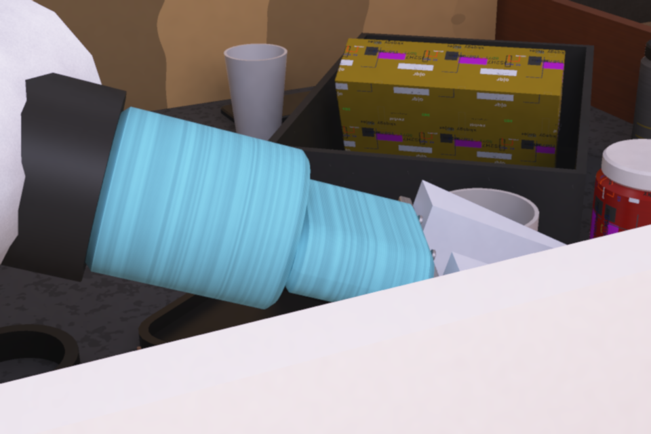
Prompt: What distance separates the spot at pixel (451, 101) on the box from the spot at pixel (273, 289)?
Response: 54.3 centimeters

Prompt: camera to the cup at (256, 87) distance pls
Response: 114.4 centimeters

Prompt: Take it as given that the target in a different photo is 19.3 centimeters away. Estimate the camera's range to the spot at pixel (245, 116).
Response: 116.5 centimeters

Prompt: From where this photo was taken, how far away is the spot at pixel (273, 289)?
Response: 41.2 centimeters

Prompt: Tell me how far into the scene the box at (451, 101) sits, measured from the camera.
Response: 92 centimeters

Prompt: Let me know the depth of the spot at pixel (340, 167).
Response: 83.1 centimeters

